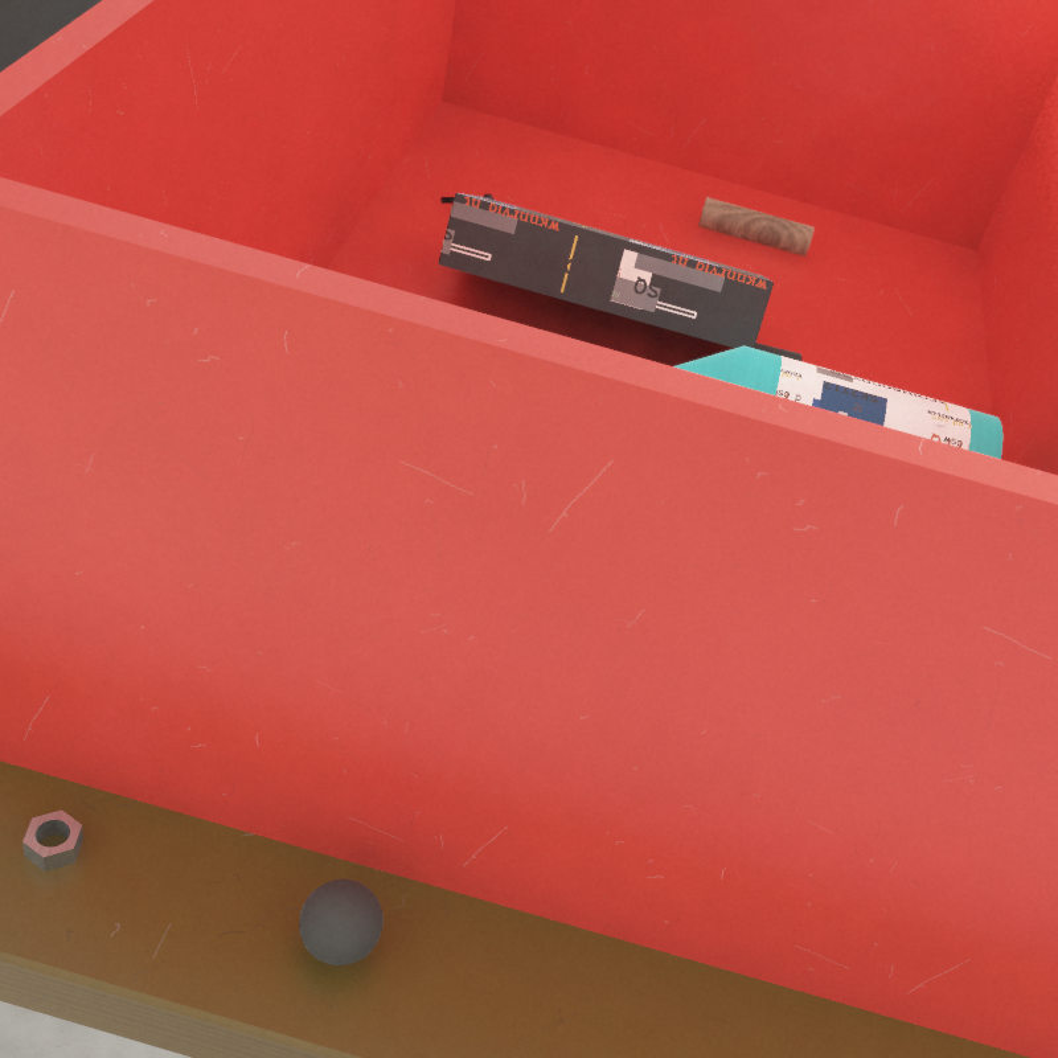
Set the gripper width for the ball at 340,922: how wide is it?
About 0.026 m

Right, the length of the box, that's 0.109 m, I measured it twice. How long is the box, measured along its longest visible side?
0.109 m

